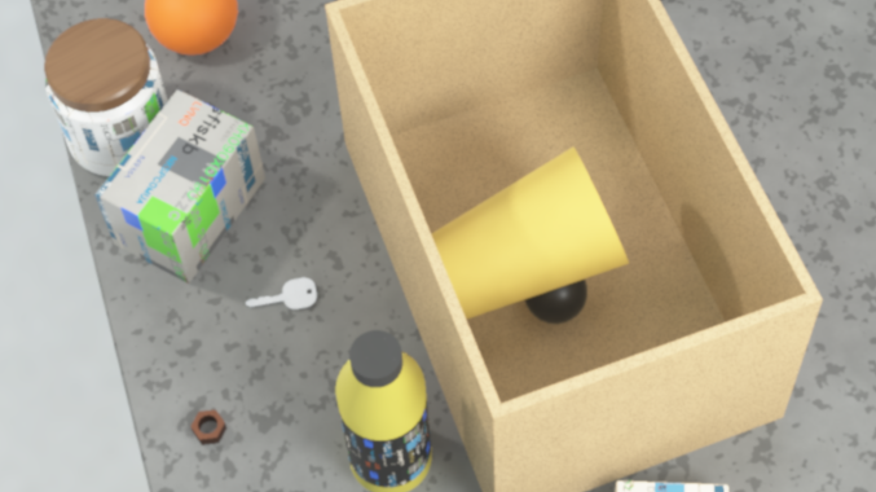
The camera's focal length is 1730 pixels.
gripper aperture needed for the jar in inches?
2.9 in
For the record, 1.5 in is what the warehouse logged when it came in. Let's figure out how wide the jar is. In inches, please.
1.5 in
